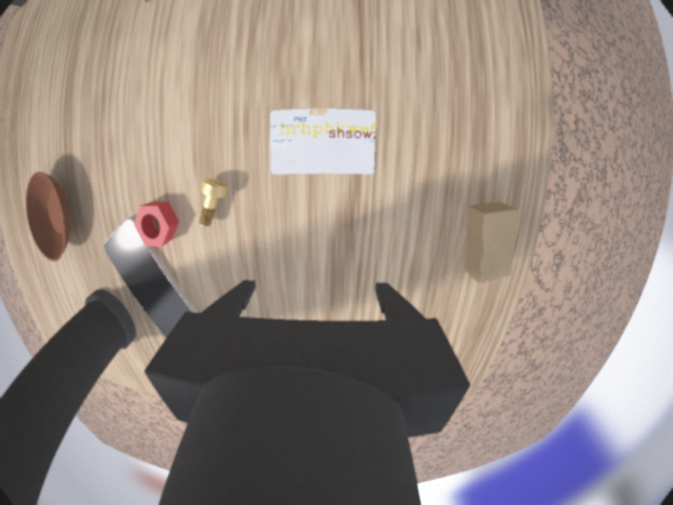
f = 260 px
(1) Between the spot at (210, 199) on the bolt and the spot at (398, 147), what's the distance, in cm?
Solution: It comes to 16.1 centimeters.
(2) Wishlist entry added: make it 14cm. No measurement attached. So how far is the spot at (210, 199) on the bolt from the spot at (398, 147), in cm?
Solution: approx 16.1 centimeters
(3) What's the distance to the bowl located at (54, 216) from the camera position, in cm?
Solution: It's roughly 18.6 centimeters from the lens.
